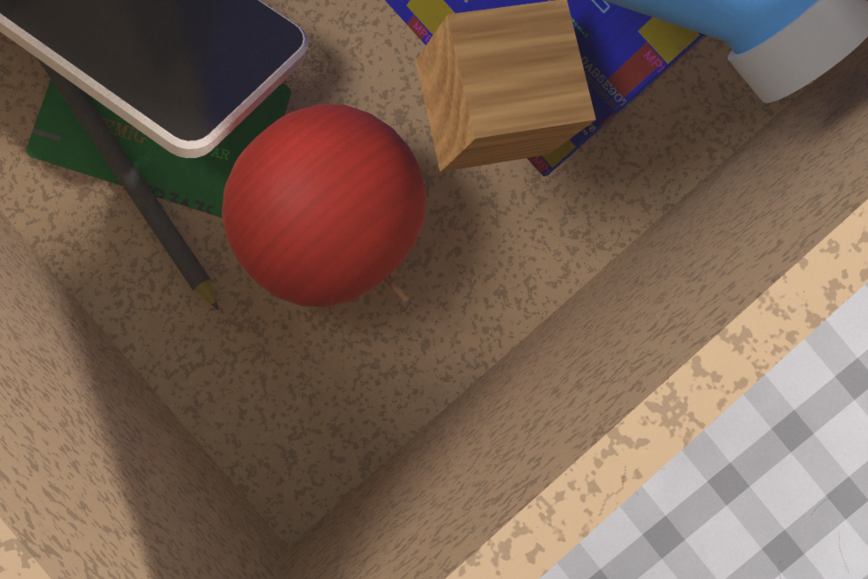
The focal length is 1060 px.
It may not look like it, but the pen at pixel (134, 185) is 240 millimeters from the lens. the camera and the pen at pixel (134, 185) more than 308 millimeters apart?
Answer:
No
